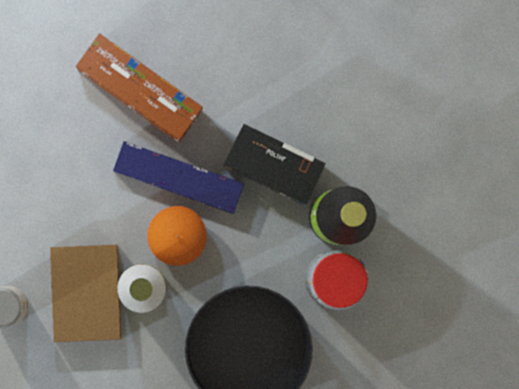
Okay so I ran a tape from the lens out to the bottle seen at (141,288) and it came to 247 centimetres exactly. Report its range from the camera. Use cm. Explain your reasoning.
Depth = 247.0 cm, as given
Answer: 247.0 cm
